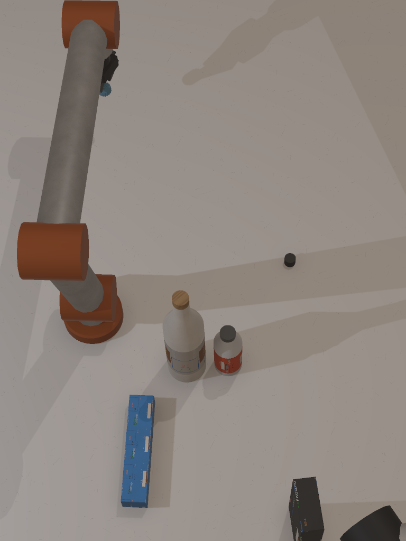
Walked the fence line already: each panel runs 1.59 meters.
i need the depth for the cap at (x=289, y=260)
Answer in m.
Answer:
It's roughly 2.27 meters from the lens.
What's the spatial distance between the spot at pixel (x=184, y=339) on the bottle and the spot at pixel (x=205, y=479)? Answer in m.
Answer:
Looks like 0.28 meters.
